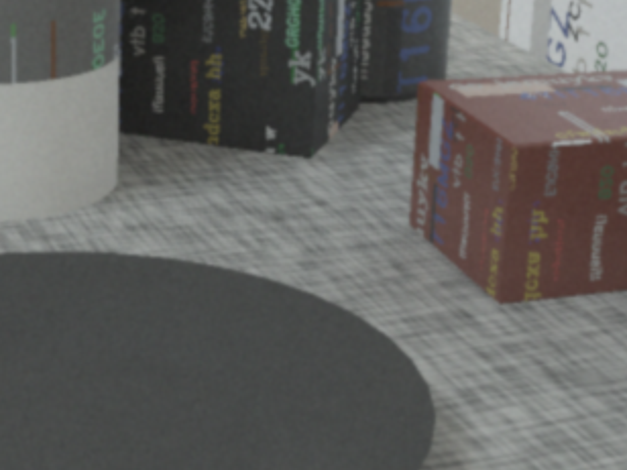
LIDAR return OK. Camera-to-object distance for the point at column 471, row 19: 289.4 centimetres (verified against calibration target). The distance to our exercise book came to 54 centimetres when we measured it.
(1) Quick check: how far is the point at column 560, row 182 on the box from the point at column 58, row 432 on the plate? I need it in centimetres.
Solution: 14.9 centimetres.
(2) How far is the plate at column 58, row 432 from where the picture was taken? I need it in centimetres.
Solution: 36.3 centimetres.
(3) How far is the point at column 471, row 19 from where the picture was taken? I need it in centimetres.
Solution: 289.4 centimetres.
